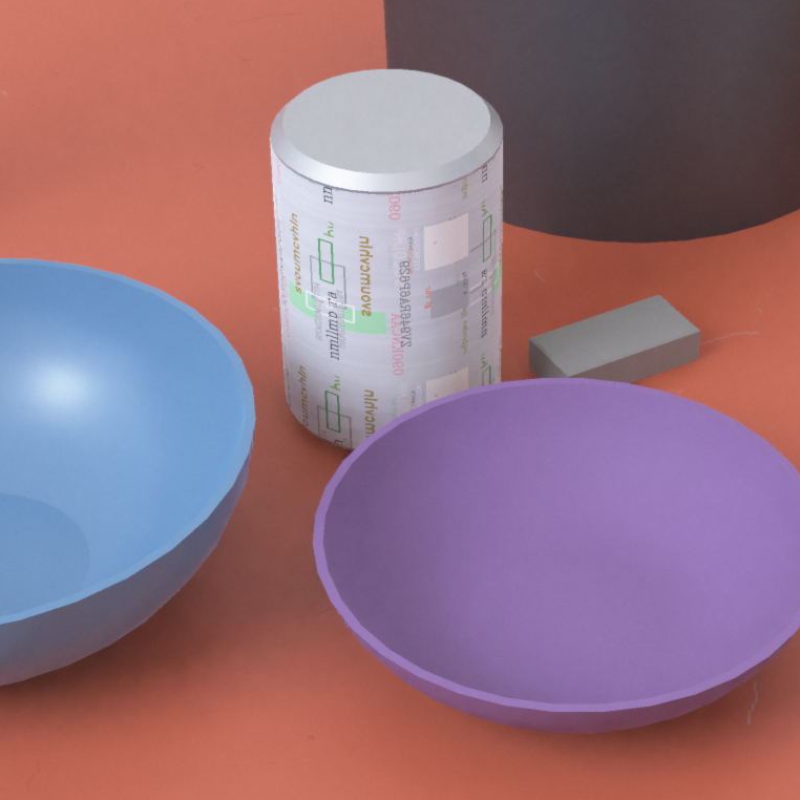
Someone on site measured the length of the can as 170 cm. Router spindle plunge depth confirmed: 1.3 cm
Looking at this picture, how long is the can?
170 cm can't be right. It looks like about 11.2 cm.
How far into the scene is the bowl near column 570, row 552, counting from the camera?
72.2 cm
